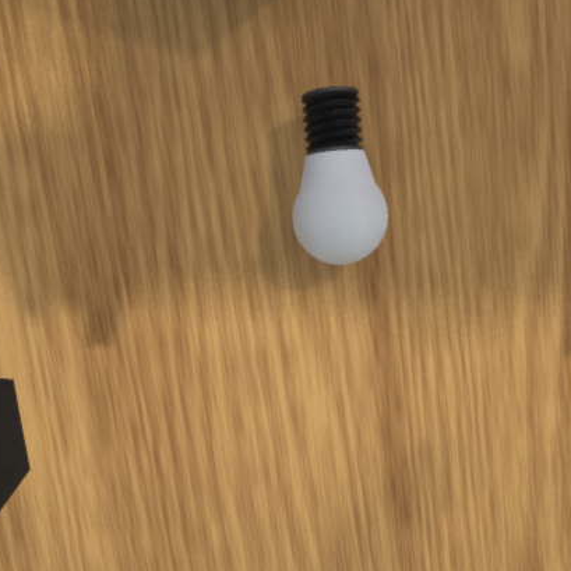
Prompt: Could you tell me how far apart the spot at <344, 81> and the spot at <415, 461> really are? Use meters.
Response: ~0.09 metres

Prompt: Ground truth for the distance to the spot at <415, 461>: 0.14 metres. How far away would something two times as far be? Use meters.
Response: 0.28 metres

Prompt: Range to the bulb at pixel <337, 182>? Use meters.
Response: ~0.12 metres

